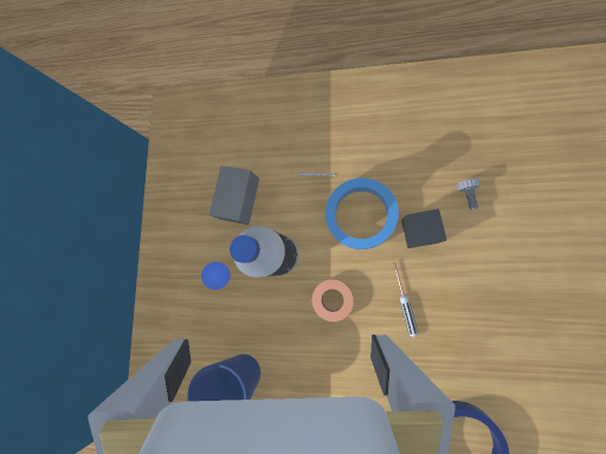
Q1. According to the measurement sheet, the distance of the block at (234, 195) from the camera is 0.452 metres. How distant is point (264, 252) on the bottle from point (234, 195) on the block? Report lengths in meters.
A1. 0.145 metres

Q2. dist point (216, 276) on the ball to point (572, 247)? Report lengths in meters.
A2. 0.491 metres

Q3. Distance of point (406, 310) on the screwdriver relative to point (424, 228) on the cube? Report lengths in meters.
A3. 0.116 metres

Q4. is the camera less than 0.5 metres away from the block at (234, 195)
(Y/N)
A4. Y

